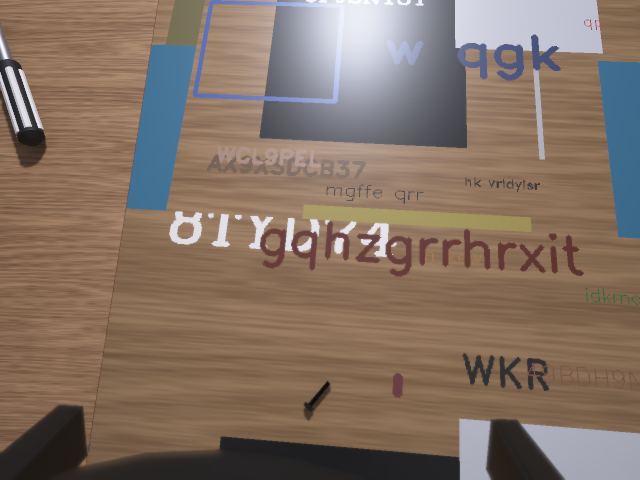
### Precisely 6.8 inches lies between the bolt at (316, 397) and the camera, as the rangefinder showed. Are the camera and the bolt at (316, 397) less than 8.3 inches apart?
Yep

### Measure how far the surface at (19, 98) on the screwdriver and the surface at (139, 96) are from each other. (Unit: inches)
Straight line: 1.9 inches.

